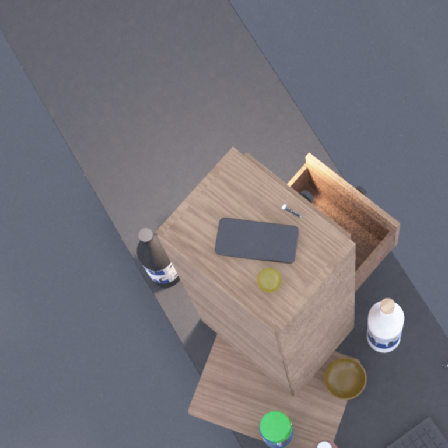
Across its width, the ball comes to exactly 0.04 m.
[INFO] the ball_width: 0.04 m
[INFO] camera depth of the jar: 2.46 m
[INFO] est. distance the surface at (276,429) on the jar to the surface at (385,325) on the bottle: 0.31 m
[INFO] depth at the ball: 1.96 m
